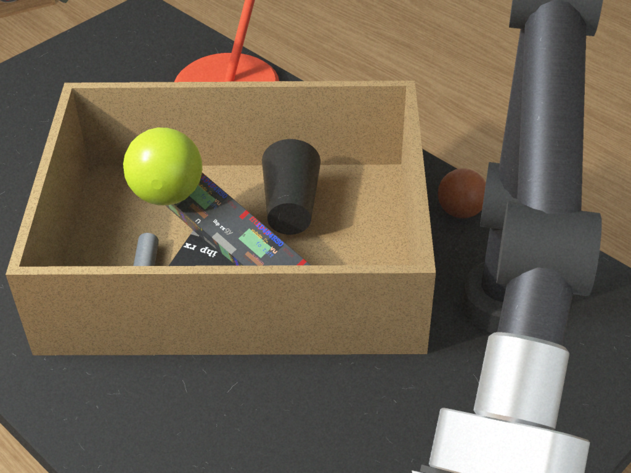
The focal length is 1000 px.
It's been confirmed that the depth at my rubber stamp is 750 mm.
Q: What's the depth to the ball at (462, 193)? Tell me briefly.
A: Approximately 1113 mm.
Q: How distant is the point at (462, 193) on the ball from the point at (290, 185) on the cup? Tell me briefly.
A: It comes to 191 mm.
